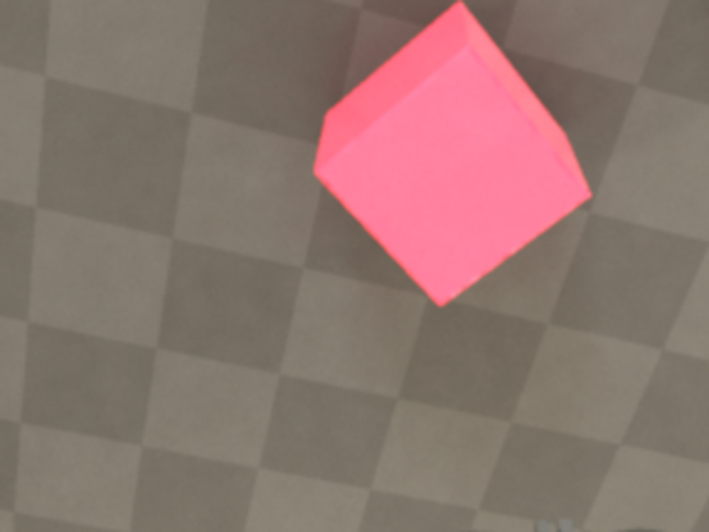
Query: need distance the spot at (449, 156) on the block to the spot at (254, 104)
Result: 6 cm.
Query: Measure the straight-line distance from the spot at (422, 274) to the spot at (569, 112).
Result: 5.9 cm.
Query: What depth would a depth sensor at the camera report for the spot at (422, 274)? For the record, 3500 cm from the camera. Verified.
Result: 3500 cm can't be right. It looks like about 21.1 cm.
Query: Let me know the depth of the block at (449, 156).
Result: 19.9 cm.
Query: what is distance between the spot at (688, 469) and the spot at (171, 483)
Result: 15.3 cm.
